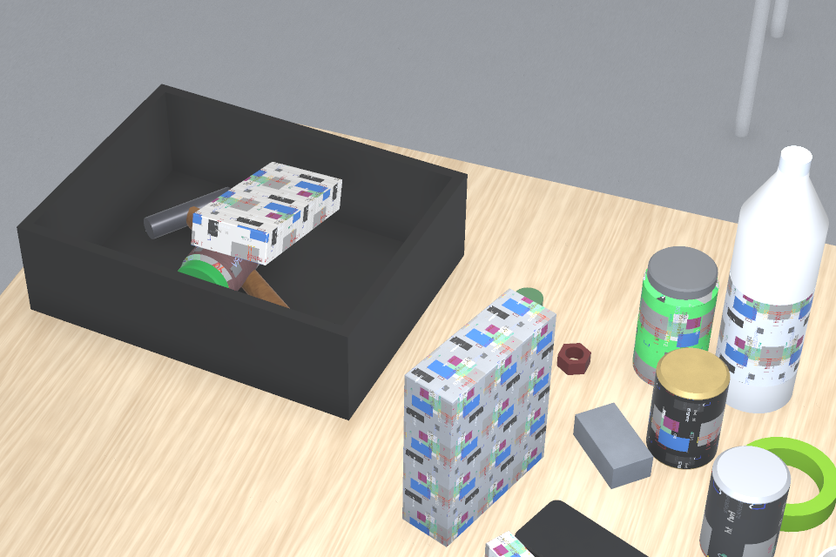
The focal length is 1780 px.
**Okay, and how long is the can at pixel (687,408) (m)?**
0.13 m

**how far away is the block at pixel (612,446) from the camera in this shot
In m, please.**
1.81 m

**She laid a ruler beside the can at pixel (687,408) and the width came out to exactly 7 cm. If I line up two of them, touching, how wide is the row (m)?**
0.14 m

